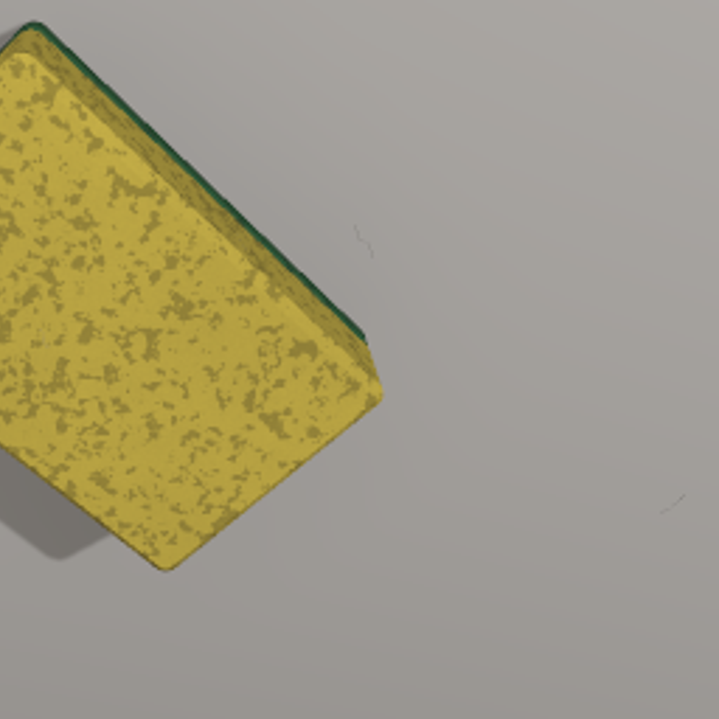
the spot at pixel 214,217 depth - 215 mm
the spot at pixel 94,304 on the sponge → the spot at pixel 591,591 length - 148 mm
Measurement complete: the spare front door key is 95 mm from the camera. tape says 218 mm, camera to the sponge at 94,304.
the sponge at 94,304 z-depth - 218 mm
